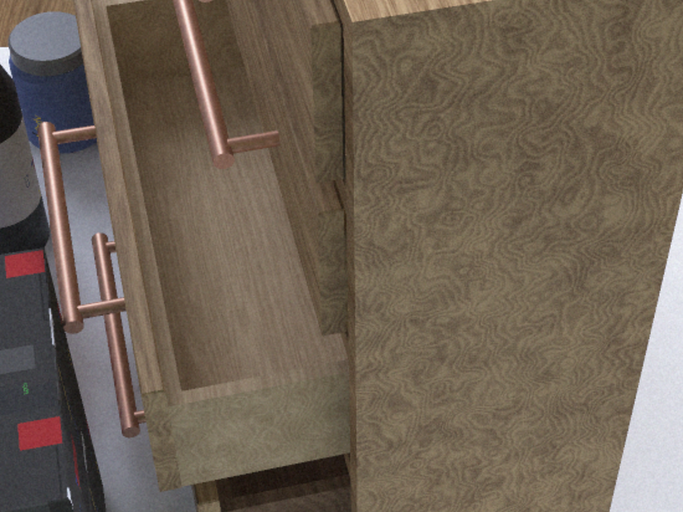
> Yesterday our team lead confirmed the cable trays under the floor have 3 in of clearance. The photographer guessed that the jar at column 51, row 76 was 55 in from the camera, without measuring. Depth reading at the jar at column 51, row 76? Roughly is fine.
42 in
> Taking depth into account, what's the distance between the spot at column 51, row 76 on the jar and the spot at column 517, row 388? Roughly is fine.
19 in
